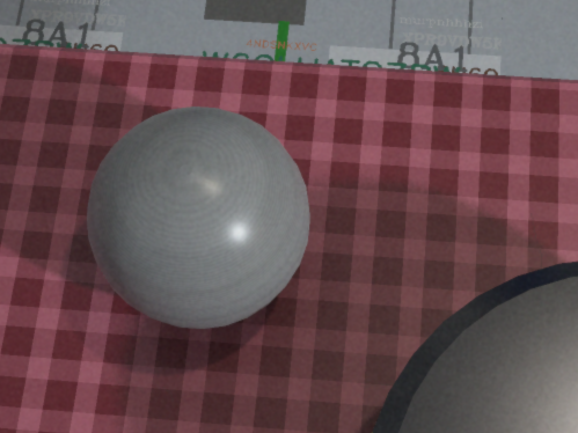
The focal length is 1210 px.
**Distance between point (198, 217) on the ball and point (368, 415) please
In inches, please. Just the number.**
2.1

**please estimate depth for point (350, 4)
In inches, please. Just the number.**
49

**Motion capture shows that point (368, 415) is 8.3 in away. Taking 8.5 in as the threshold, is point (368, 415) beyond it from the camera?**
no

